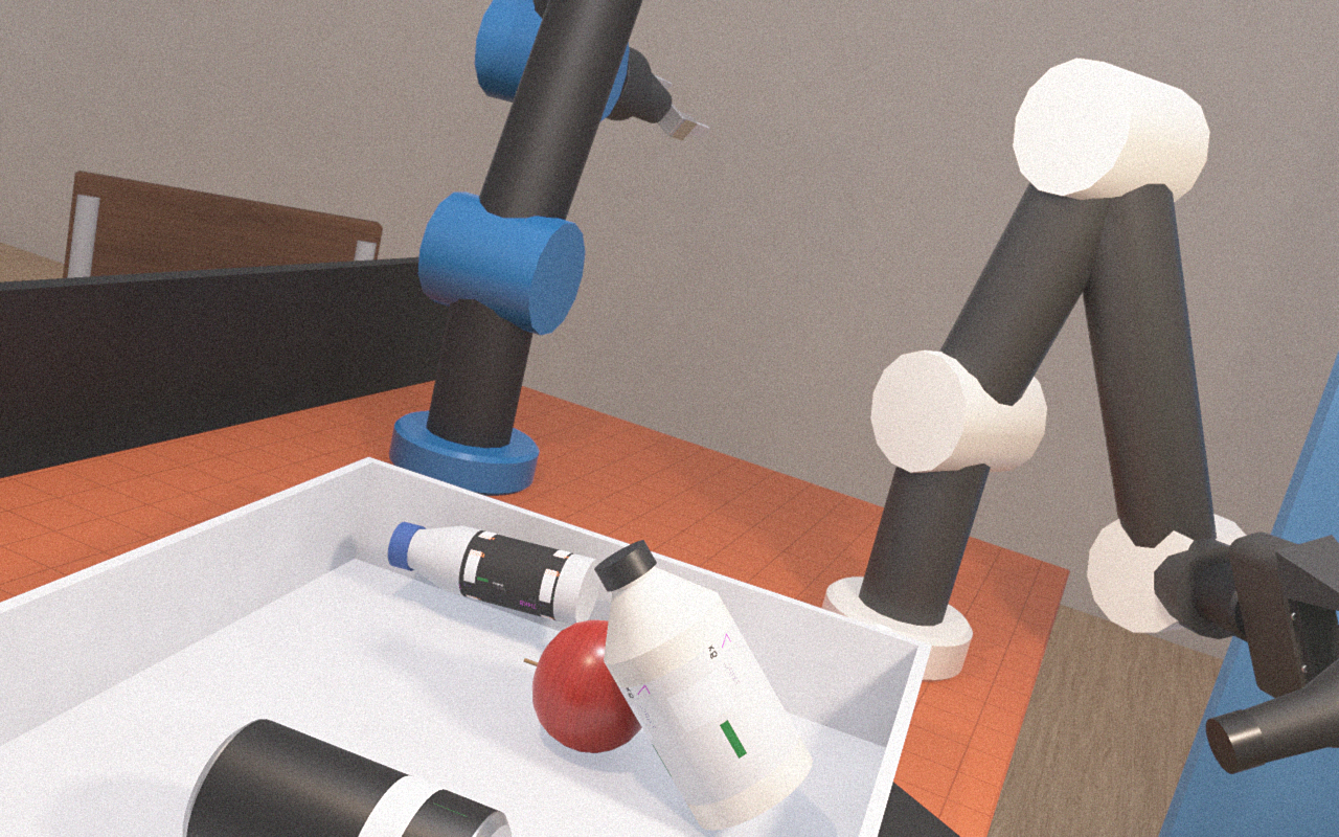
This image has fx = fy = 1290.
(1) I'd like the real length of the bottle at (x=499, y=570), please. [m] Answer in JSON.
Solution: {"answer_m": 0.139}
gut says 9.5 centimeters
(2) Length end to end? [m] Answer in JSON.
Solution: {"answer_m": 0.139}
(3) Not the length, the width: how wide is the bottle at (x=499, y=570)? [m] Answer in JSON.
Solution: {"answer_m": 0.042}
